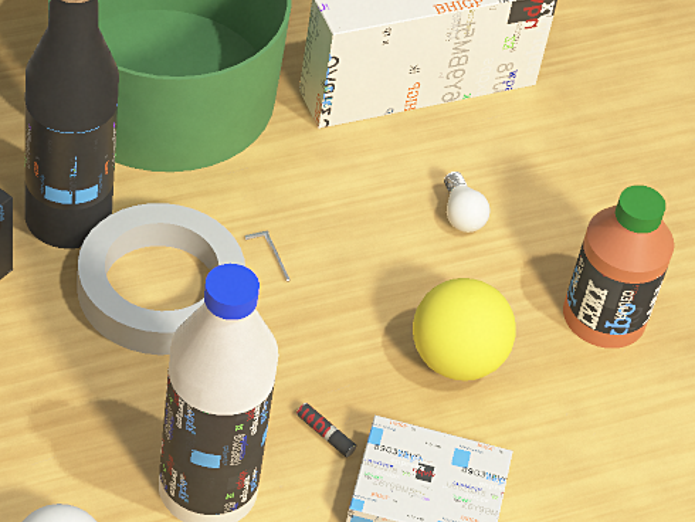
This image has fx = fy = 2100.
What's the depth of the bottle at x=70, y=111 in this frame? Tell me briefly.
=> About 131.7 cm from the camera.
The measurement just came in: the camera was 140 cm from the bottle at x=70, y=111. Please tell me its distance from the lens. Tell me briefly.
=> It's 140 cm.
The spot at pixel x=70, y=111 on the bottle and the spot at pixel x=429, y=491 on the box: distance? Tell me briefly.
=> Straight line: 34.7 cm.
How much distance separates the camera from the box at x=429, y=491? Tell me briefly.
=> It's 137.8 cm away.
